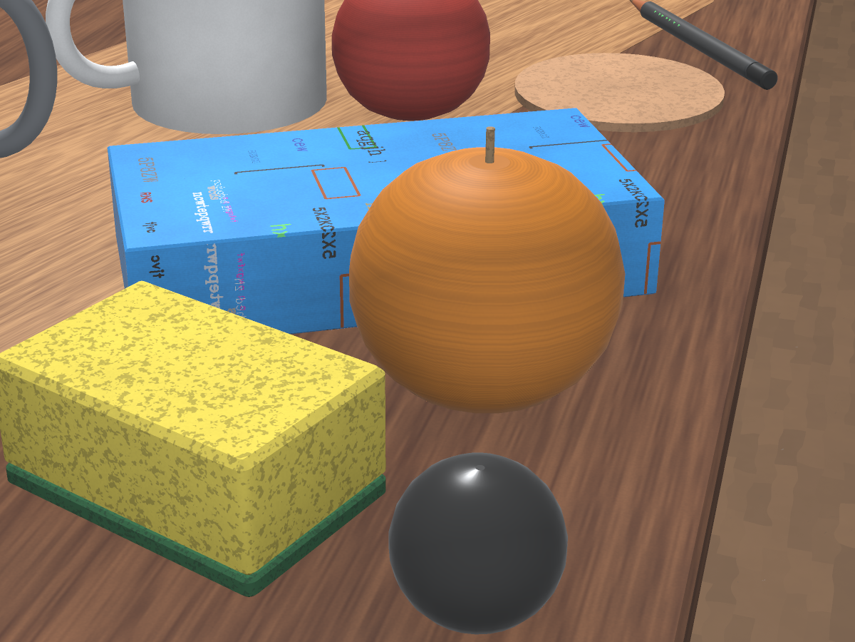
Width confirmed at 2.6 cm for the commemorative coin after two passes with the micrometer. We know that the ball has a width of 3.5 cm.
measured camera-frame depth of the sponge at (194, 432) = 30.9 cm.
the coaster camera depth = 58.2 cm.
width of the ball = 3.5 cm.
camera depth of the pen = 62.5 cm.
